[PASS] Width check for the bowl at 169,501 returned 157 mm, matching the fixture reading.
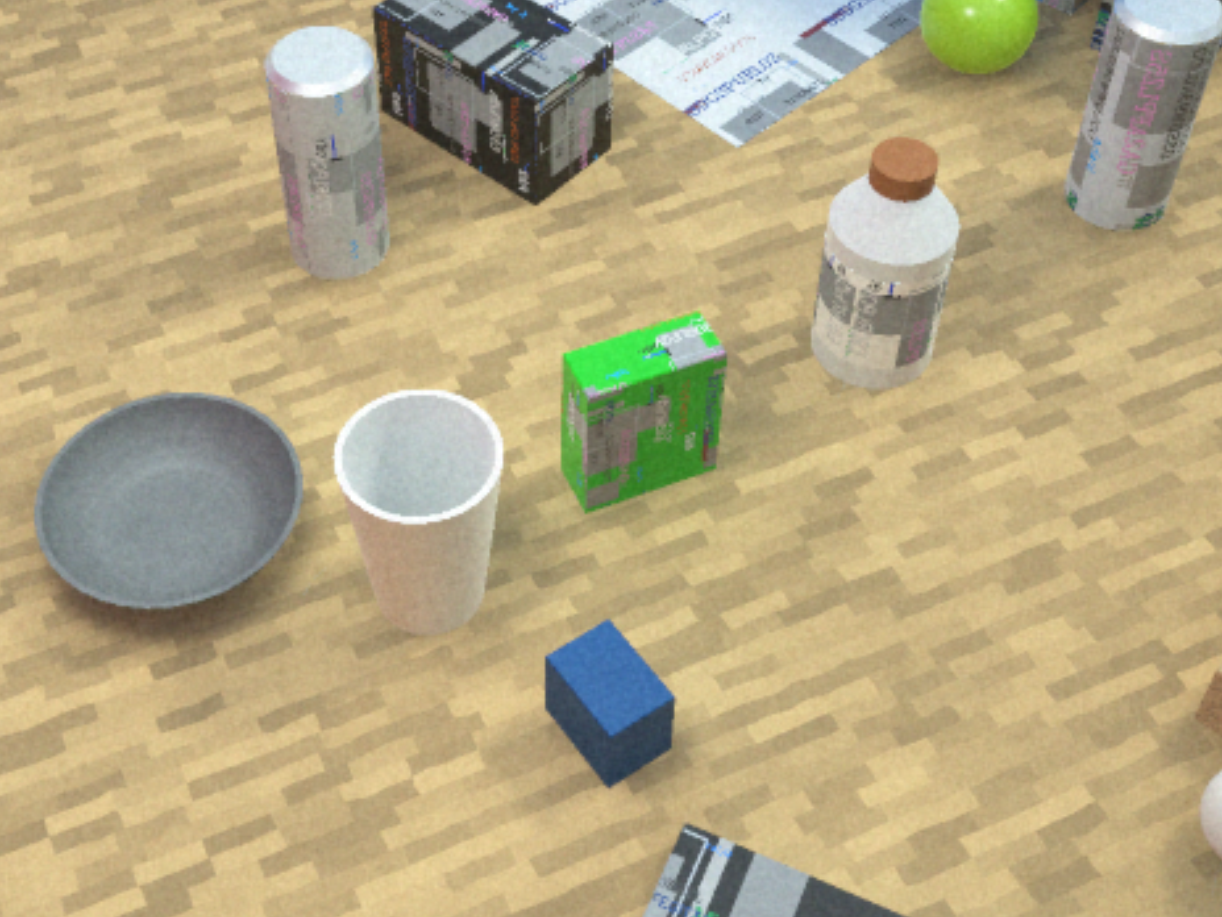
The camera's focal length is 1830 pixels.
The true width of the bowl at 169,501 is 157 mm.
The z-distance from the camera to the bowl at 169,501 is 1124 mm.
